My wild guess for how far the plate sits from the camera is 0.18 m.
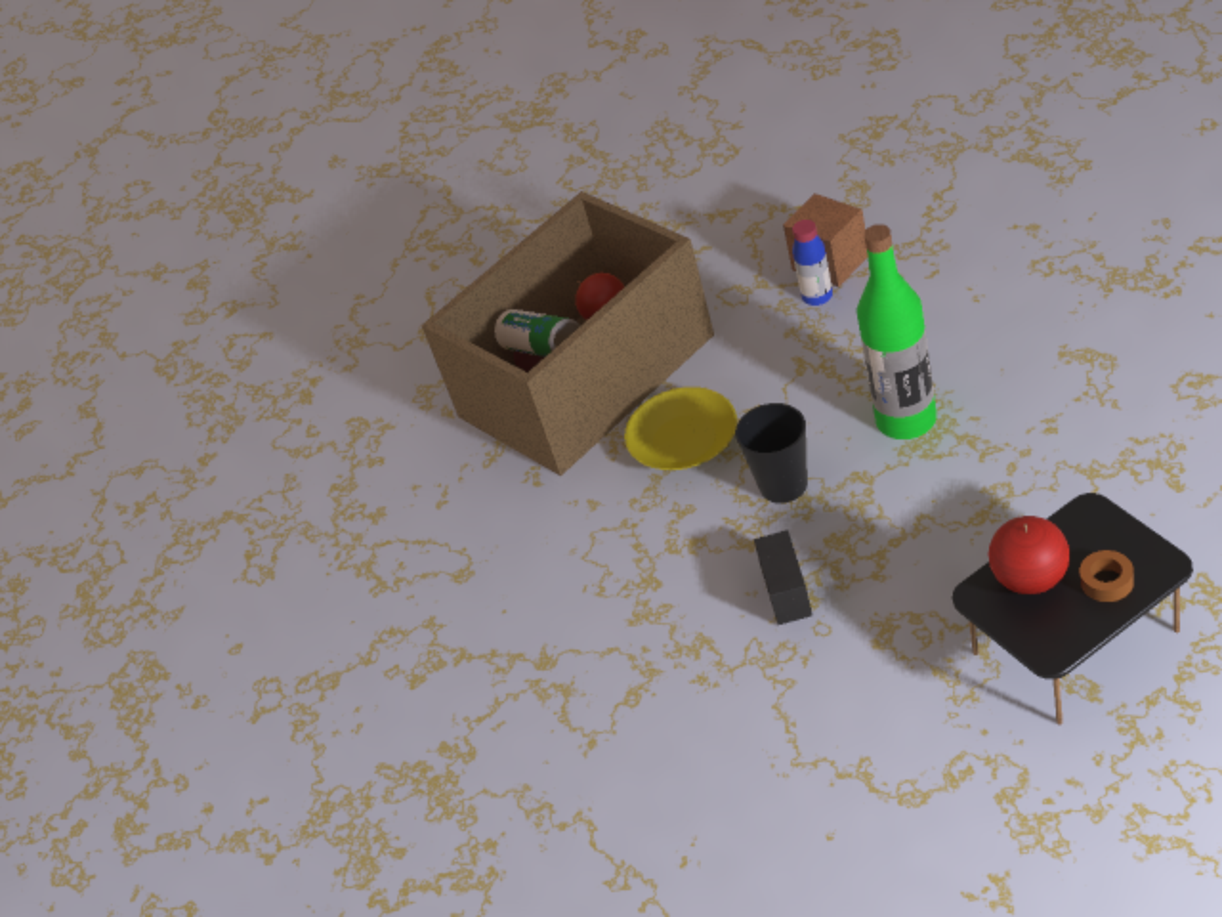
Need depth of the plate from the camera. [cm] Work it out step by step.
True size ≈ 13.8 cm
Endpoints: (627, 427), (734, 427)
Size in pixels = 734 - 627 = 107 px
Focal length ≈ 1840 px
Distance from the camera = focal length × true size / size in pixels = 1840 × 13.8 / 107 = 237.3 cm
